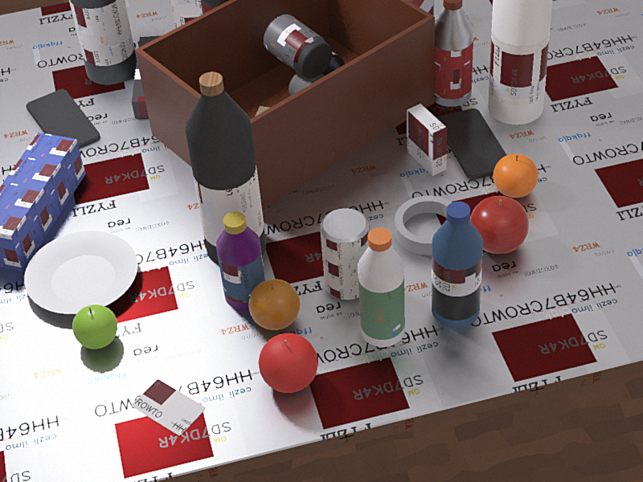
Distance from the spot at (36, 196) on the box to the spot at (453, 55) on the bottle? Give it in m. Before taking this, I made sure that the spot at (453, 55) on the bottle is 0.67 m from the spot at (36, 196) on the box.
0.67 m
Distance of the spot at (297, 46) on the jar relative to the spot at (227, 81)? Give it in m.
About 0.17 m
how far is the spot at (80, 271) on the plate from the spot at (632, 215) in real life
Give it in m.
About 0.8 m
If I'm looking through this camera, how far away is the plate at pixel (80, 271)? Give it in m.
About 1.82 m
